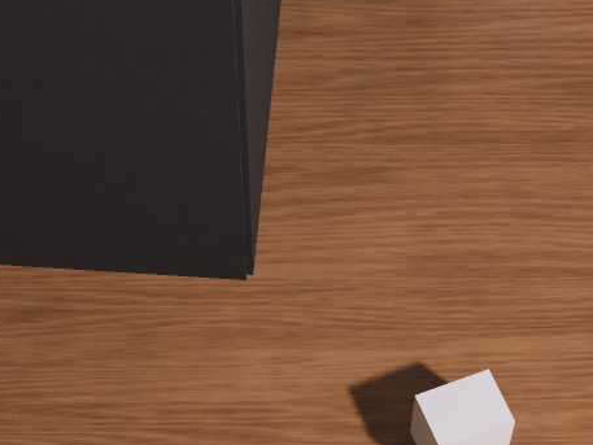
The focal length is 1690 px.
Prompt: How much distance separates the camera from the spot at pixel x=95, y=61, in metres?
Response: 0.772 metres

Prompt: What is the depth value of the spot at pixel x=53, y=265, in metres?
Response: 0.931 metres

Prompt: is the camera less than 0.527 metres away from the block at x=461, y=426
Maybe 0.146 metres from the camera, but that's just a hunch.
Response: no

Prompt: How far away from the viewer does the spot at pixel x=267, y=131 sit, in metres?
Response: 0.983 metres

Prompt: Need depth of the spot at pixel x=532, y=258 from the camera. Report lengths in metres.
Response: 0.937 metres

